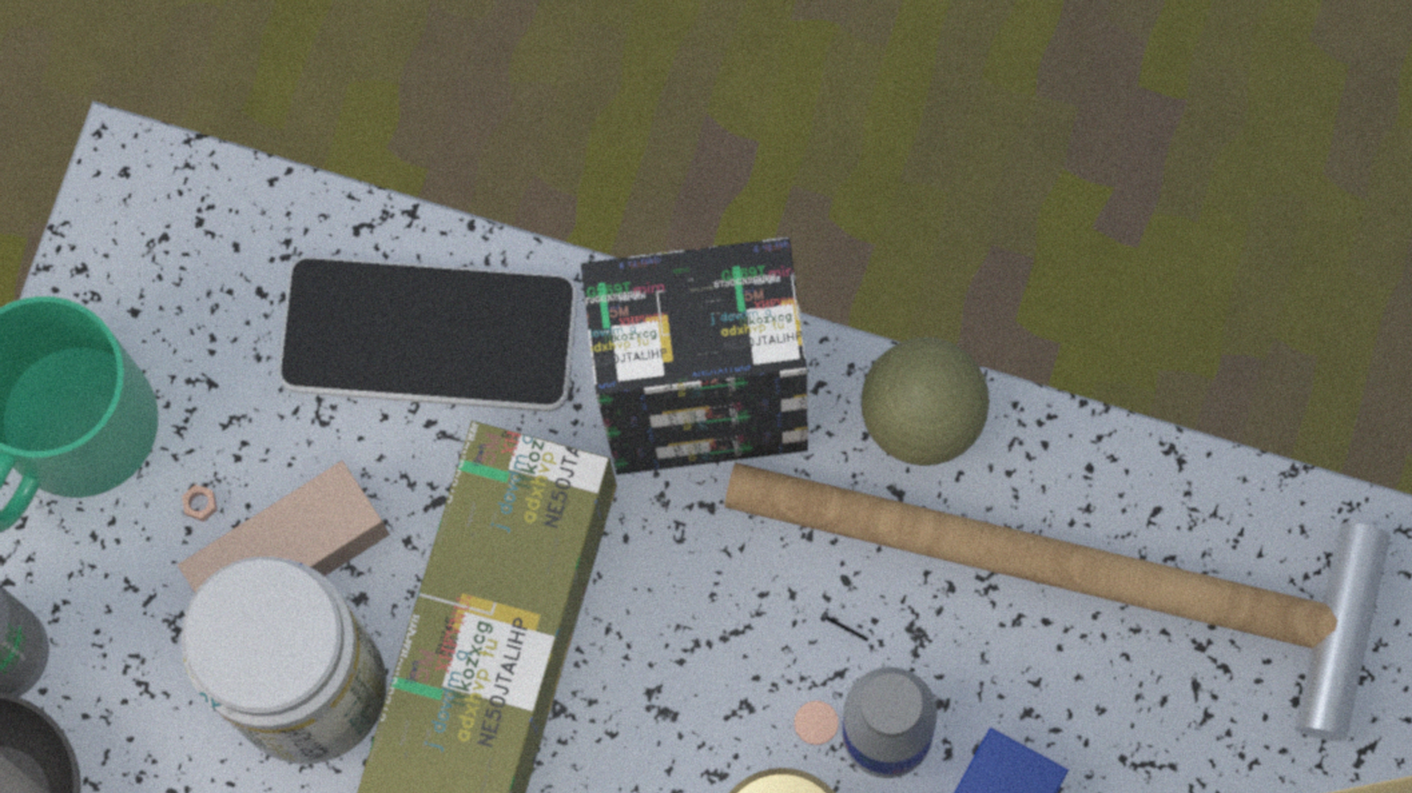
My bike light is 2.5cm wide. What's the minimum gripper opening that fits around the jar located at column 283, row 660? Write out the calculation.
Depth: about 156.5 cm
Edge pixels: (225, 718), (343, 600)
Size in the image = sqrt((343 - 225)^2 + (718 - 600)^2) = 167 px
Focal length: about 3280 px
Real size = depth * size in the image / focal length = 156.5 * 167 / 3280 = 8.0 cm
